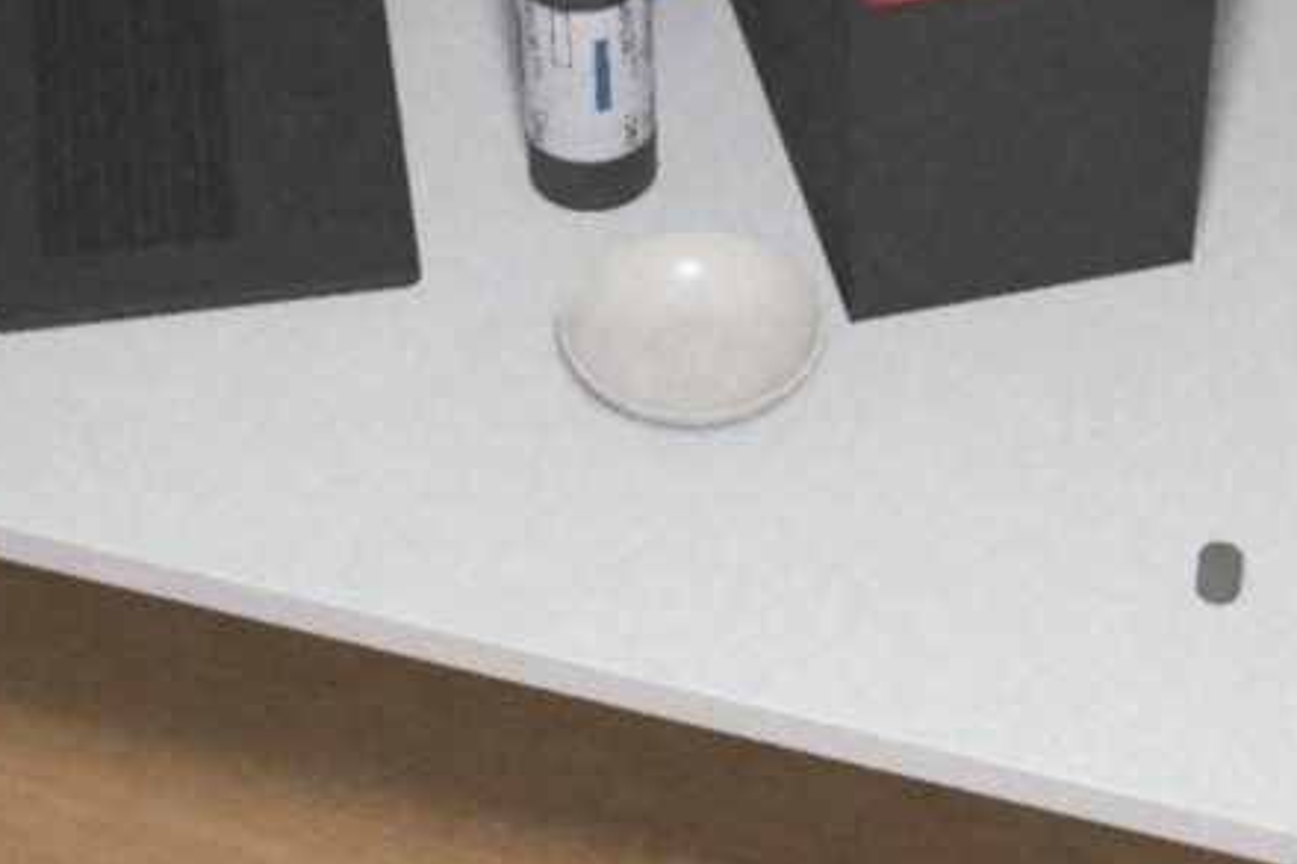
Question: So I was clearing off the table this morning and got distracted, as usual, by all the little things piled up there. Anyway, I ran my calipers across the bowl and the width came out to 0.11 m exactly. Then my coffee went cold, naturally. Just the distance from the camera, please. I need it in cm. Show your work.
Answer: True size = 11.0 cm (from the question)
Edges: (561, 325), (823, 325)
Size in the image = 823 - 561 = 262 px
Focal length: about 3970 px
Distance from the camera = focal length * true size / size in the image = 3970 * 11.0 / 262 = 166.7 cm
